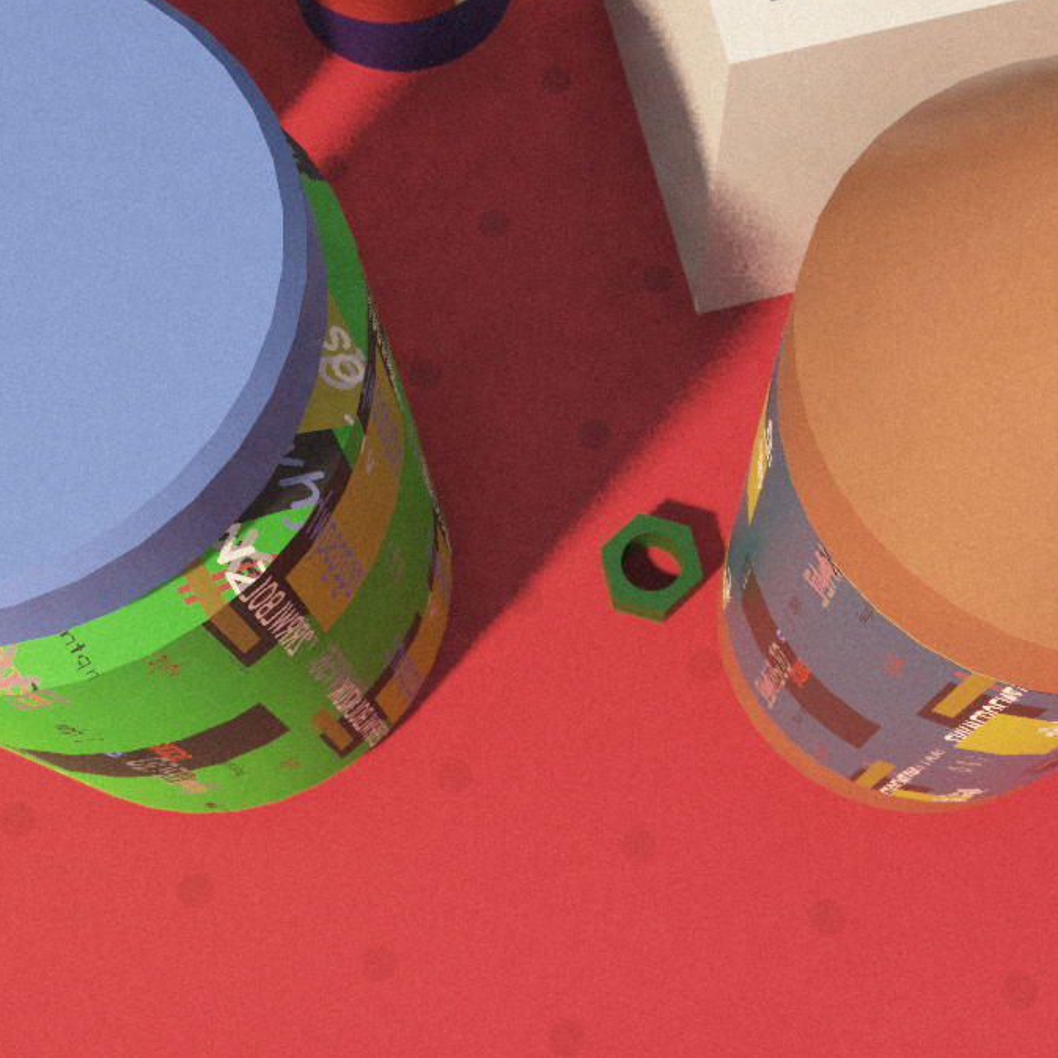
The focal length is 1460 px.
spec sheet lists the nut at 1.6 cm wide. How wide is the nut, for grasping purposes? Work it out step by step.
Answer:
Physical size = 1.6 cm, as given
There's nothing to calculate: the width is 1.6 cm.
